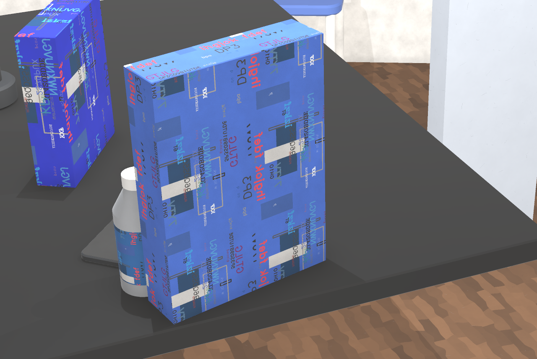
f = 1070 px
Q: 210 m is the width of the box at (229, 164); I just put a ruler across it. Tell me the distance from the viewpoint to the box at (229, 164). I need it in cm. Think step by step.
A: 210 m can't be right, so I'll go by the picture.
Physical size: about 20.8 cm
Edge pixels: (135, 181), (324, 161)
Size in the image = sqrt((324 - 135)^2 + (181 - 161)^2) = 190 px
Depth = focal length * physical size / size in the image = 1070 * 20.8 / 190 = 117.1 cm
